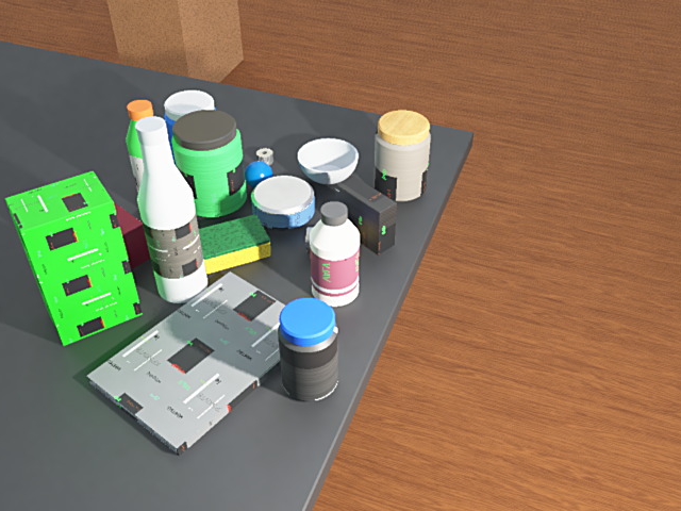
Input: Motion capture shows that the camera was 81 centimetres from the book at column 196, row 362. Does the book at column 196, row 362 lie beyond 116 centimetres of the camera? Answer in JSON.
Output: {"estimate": false}
